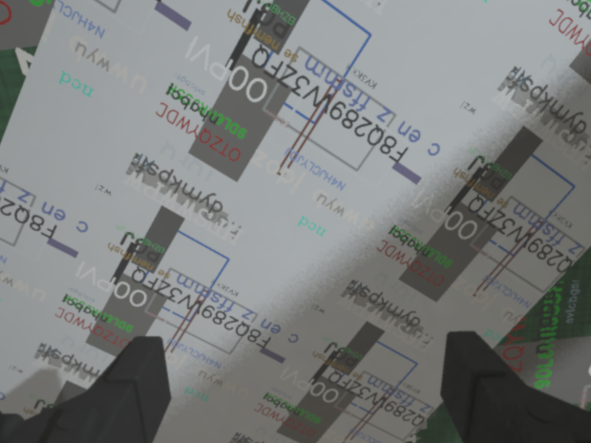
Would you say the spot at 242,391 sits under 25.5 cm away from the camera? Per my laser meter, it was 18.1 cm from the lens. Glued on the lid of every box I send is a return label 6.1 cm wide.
Yes
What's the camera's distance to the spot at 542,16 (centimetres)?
About 13.3 cm
